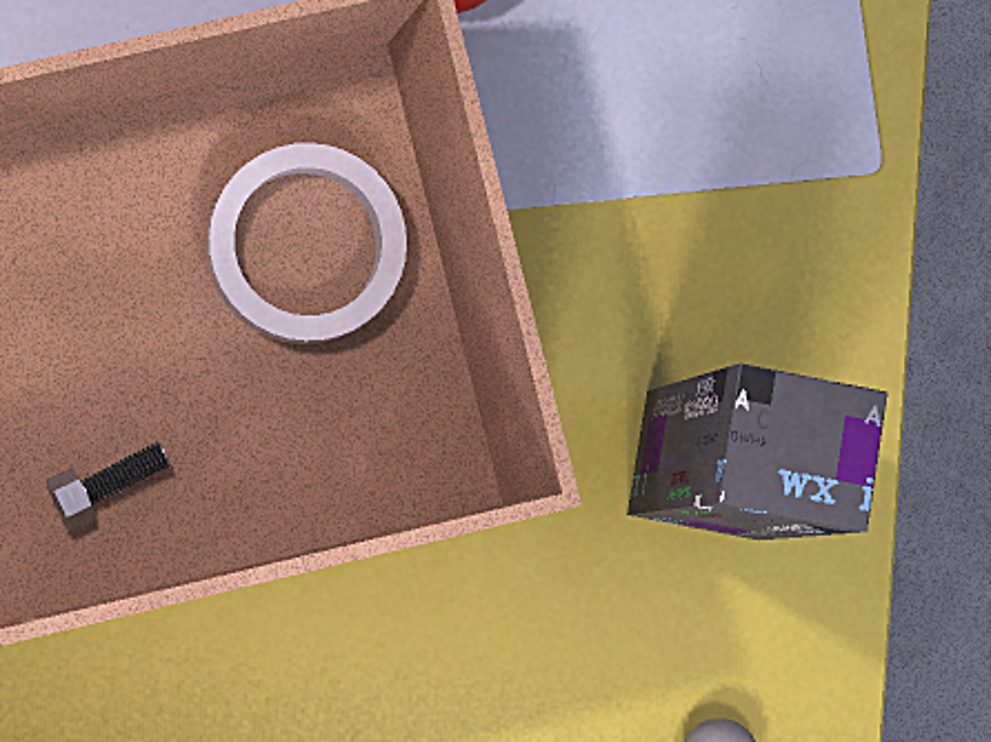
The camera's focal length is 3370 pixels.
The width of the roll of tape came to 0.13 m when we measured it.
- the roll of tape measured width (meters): 0.13
